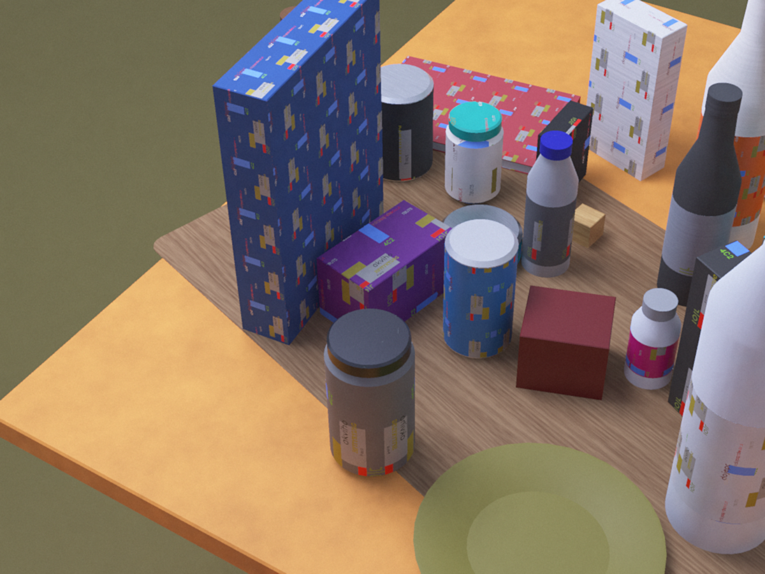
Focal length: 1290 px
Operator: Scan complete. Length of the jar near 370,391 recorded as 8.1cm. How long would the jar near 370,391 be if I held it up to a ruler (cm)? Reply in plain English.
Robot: The true length of the jar near 370,391, not its pixel size, is 8.1cm.
